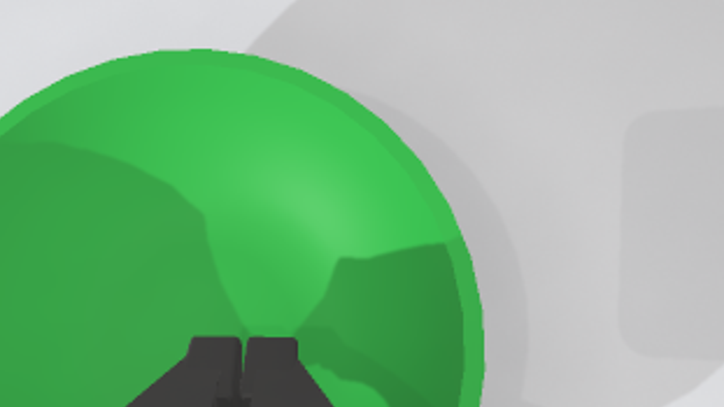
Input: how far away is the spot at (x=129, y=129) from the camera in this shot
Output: approx. 126 mm
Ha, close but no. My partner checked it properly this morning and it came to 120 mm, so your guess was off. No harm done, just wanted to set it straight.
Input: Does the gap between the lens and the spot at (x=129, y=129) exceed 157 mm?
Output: no
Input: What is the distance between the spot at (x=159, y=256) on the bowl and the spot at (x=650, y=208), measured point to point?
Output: approx. 92 mm
